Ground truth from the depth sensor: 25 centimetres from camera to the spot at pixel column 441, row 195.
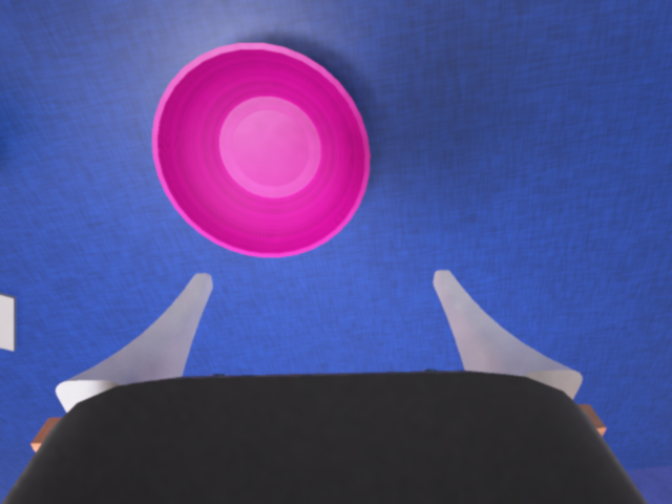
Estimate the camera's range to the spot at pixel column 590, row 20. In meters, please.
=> 0.202 m
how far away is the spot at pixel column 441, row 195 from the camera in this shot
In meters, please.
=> 0.25 m
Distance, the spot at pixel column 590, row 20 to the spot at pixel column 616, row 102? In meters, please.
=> 0.051 m
